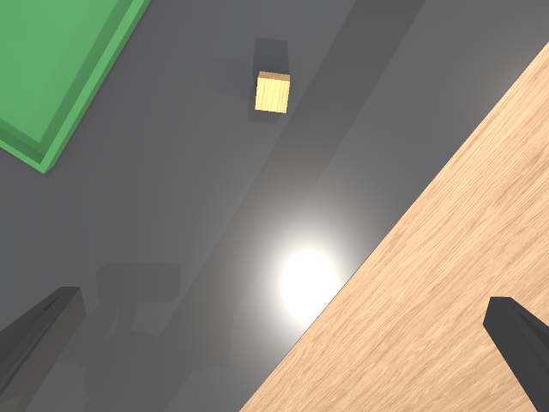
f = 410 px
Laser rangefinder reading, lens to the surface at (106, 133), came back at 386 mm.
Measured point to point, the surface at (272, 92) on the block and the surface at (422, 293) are 1461 mm apart.
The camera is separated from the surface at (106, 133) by 386 mm.
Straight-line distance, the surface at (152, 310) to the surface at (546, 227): 1461 mm.
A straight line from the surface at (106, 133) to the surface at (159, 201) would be 81 mm long.
